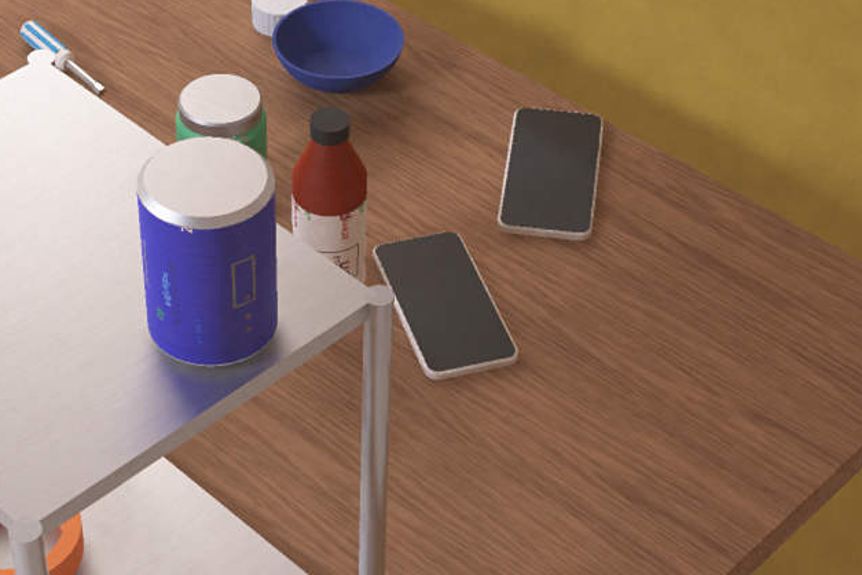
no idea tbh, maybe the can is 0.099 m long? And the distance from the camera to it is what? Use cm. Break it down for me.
Actual size ≈ 12.5 cm
Opposite edges: (203, 137), (213, 364)
Apparent size = √((213 - 203)² + (364 - 137)²) = 227 px
Focal length ≈ 2150 px
Depth = focal length · actual size / apparent size = 2150 · 12.5 / 227 = 118.4 cm
